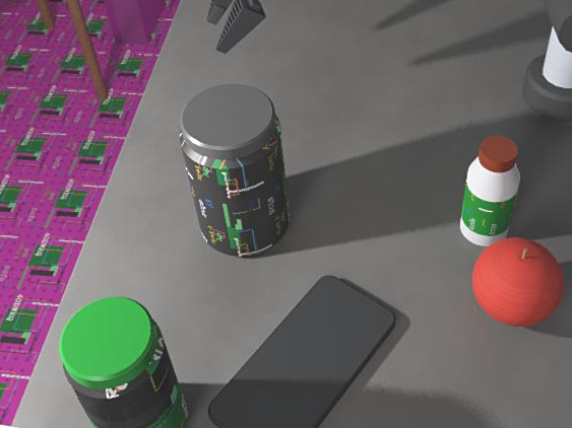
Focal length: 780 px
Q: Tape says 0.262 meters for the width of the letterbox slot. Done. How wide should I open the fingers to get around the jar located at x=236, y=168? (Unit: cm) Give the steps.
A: Depth ≈ 63.9 cm
Edge pixels: (188, 174), (283, 165)
Size in the image = √((283 - 188)² + (174 - 165)²) = 95 px
Real size = depth · size in the image / focal length = 63.9 · 95 / 780 = 7.8 cm
